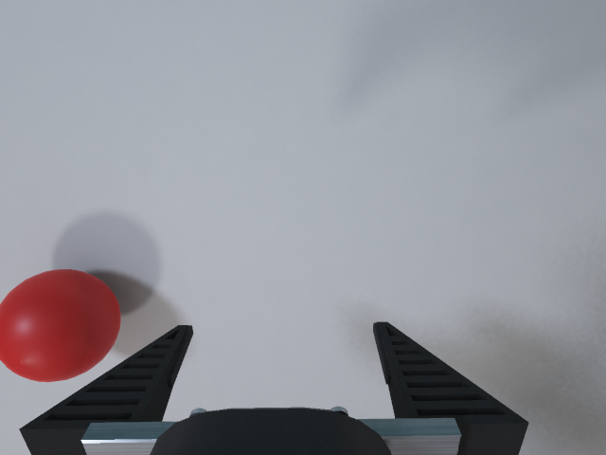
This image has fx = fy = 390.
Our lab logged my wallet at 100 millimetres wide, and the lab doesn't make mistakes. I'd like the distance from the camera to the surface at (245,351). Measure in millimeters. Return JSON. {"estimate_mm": 284}
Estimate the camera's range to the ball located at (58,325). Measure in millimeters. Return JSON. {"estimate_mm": 210}
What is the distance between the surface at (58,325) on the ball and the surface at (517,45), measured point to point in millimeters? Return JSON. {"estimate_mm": 285}
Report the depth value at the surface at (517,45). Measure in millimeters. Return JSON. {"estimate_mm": 200}
